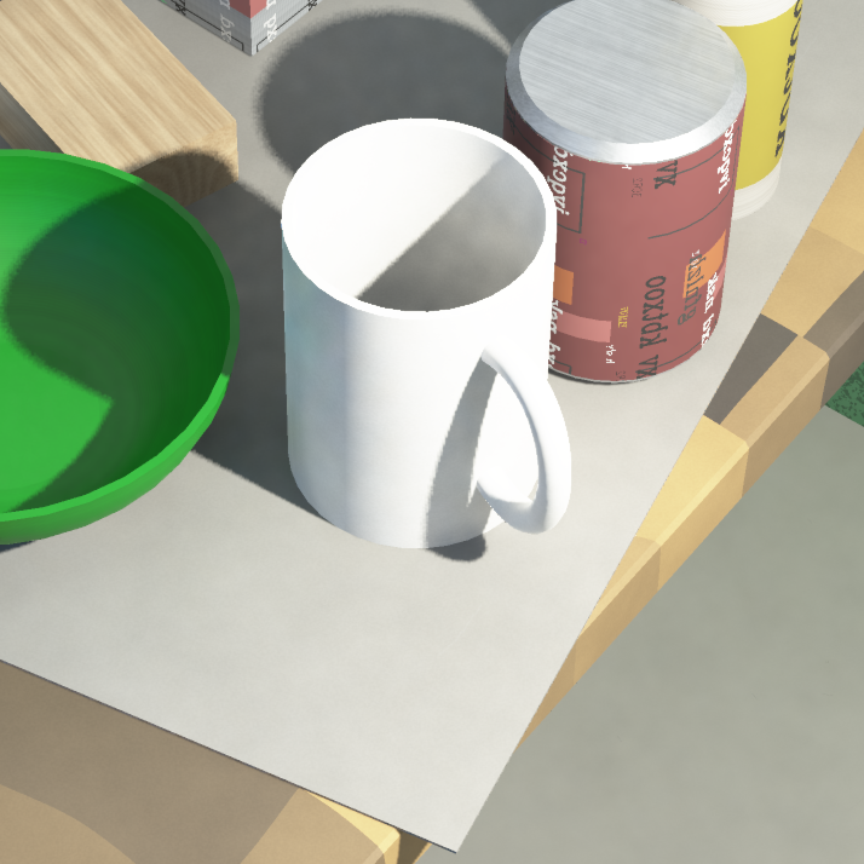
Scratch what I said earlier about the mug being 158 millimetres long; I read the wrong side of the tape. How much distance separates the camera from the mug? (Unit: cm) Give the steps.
Real size ≈ 13.3 cm
Endpoints: (409, 118), (434, 546)
Size in pixels = √((434 − 409)² + (546 − 118)²) = 429 px
Focal length ≈ 3330 px
Distance = focal length × real size / size in pixels = 3330 × 13.3 / 429 = 103.2 cm
